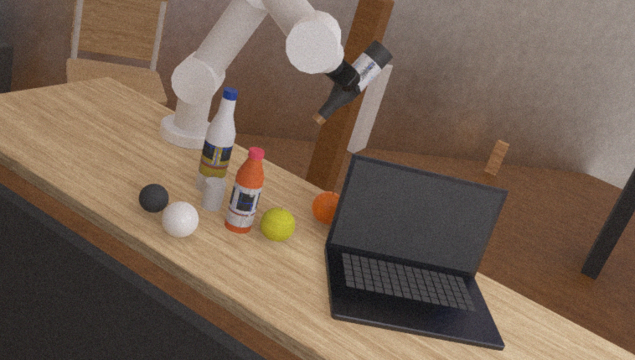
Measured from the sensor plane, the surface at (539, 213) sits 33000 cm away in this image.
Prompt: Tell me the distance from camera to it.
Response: About 426.5 cm, going by the photo. Is 33000 cm a typo?

